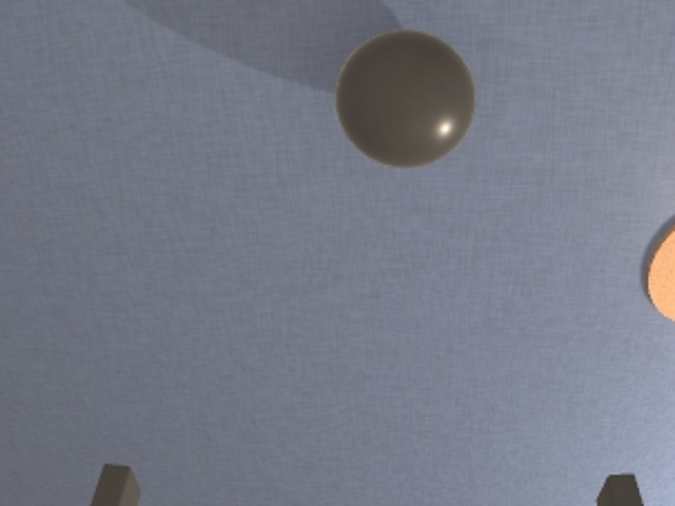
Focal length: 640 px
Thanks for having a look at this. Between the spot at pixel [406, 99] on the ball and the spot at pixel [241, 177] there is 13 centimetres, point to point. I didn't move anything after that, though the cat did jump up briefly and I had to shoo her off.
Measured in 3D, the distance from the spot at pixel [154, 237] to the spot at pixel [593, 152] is 26 centimetres.
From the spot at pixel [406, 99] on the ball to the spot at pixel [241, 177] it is 13 centimetres.
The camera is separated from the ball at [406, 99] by 26 centimetres.
